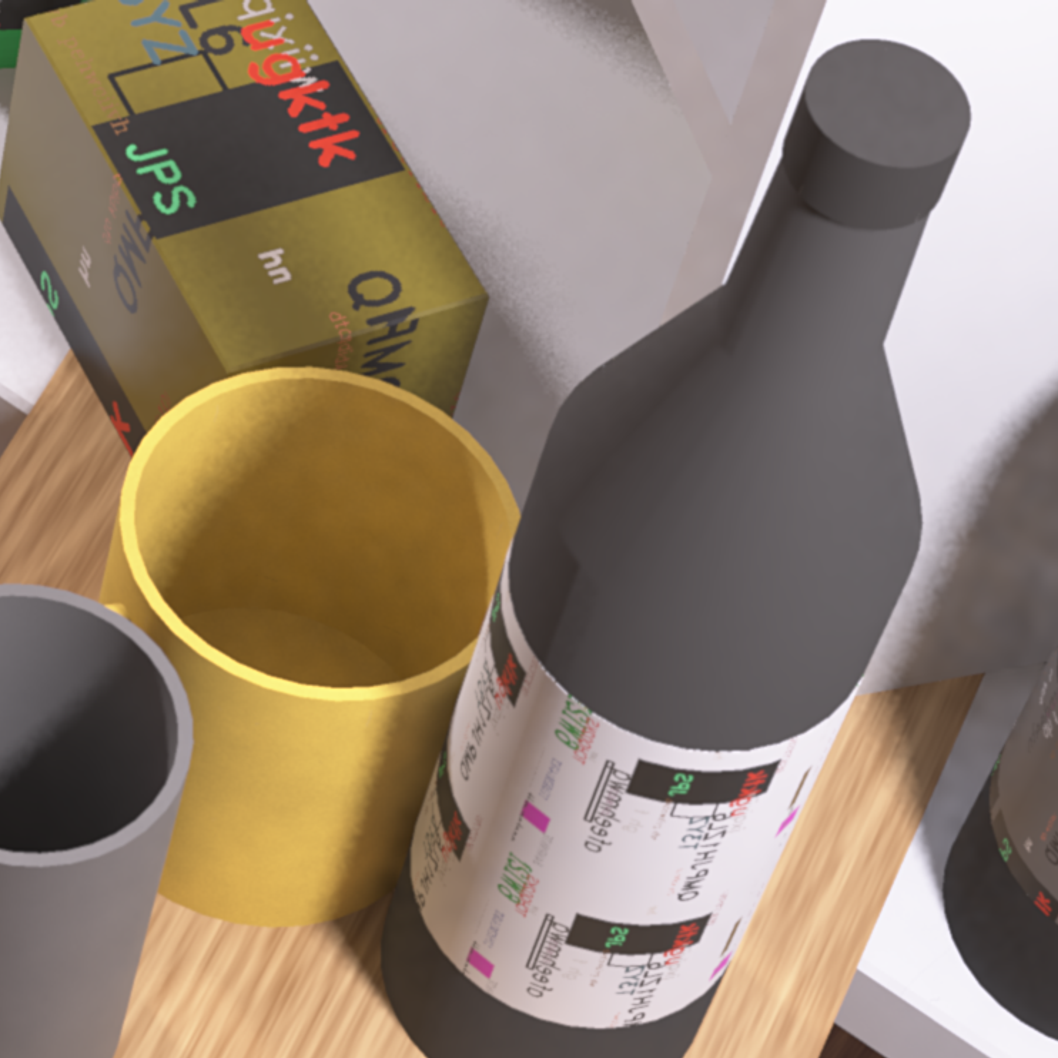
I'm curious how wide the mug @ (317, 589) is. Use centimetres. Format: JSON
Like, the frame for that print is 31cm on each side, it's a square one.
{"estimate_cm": 8.2}
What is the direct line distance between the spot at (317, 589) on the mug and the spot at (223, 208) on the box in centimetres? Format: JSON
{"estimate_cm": 9.3}
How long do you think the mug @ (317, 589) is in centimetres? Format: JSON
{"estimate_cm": 12.7}
